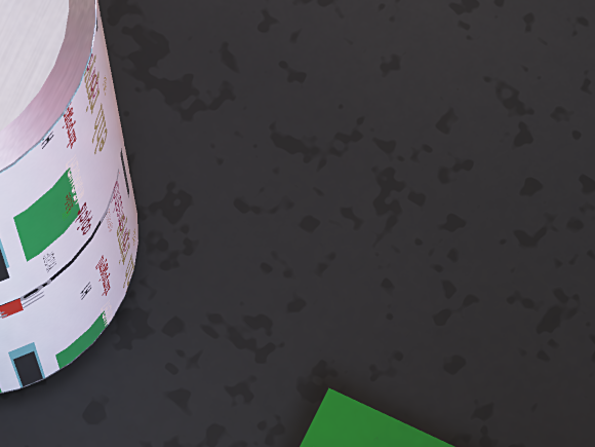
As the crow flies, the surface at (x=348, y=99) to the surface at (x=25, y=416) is 3.6 inches.
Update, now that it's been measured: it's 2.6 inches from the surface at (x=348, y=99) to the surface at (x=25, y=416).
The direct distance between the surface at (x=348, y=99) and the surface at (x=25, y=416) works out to 2.6 inches.
